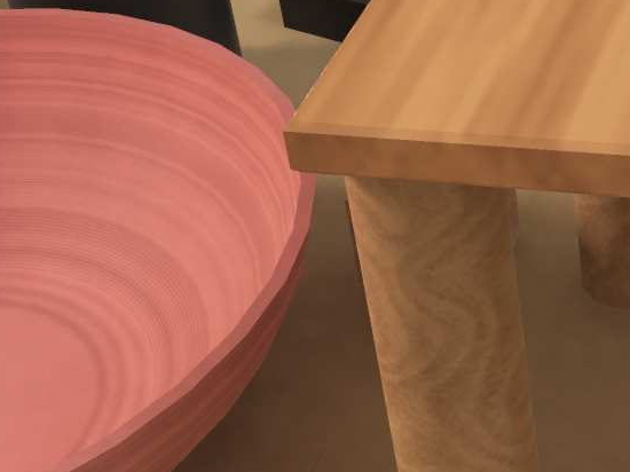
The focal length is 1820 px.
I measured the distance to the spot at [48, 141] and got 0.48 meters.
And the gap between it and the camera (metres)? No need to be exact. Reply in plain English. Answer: It's 0.48 meters away.
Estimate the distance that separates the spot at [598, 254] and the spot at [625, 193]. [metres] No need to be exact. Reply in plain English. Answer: Straight line: 0.17 meters.
